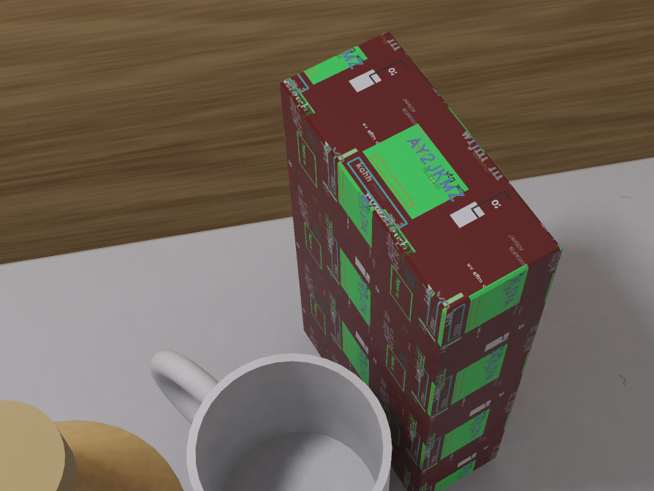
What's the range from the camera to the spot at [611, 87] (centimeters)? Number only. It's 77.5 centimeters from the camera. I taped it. 77.5
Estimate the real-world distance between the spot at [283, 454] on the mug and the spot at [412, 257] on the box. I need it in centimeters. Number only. 17.6
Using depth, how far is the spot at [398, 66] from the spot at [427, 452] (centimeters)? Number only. 13.9
